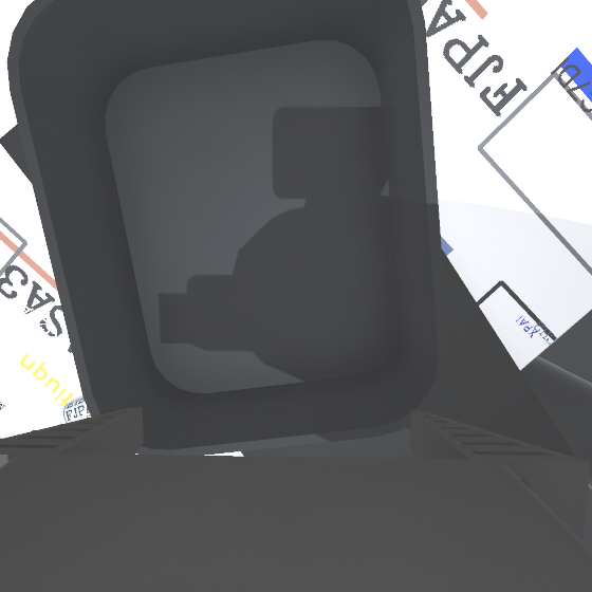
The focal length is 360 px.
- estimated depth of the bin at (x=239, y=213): 268 millimeters.
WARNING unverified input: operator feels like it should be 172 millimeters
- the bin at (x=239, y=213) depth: 268 millimeters.
